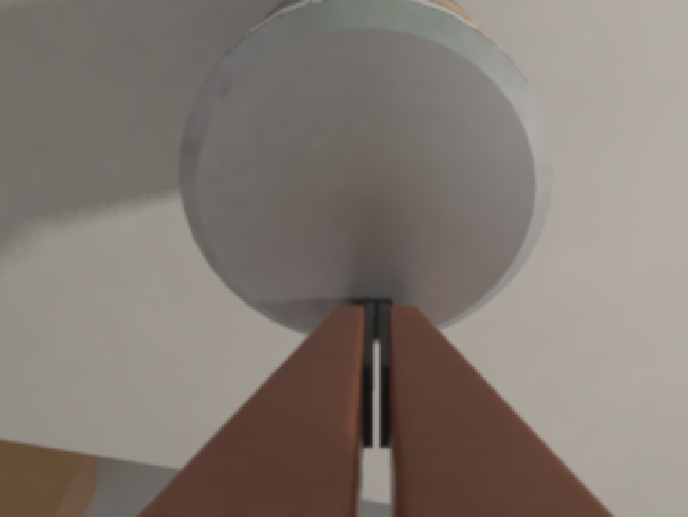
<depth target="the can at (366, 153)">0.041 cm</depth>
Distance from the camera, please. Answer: About 10.5 cm, going by the photo. Is 0.041 cm a typo?
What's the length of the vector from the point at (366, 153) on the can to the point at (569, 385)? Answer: 21.4 cm
